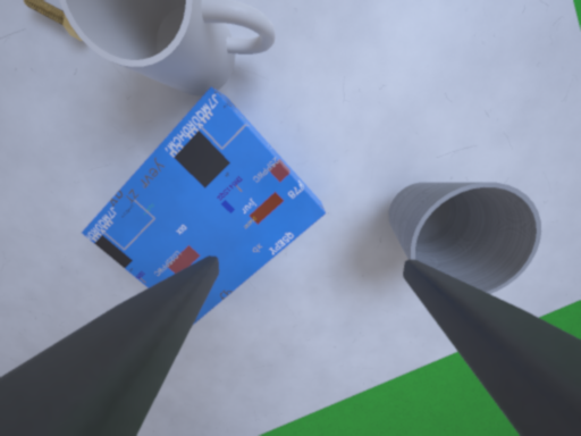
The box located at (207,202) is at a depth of 20.1cm.
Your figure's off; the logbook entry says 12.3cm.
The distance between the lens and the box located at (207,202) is 12.3cm.
